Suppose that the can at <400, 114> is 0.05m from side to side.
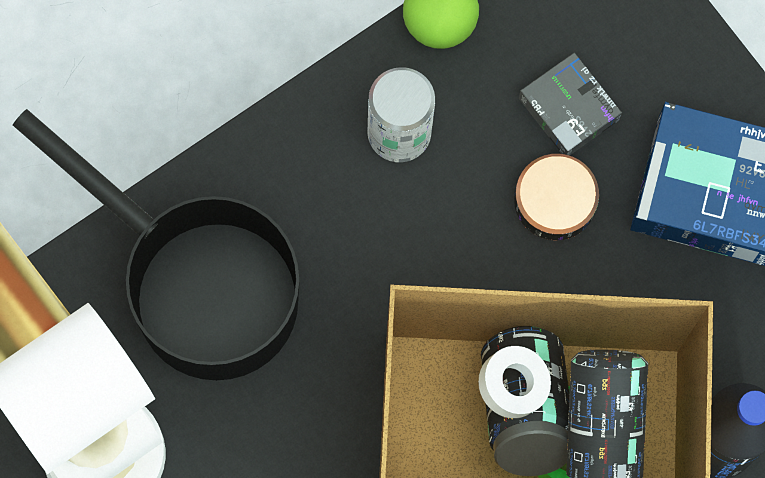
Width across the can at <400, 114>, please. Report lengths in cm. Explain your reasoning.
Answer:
True span = 5.0 cm (from the question)
Answer: 5.0 cm
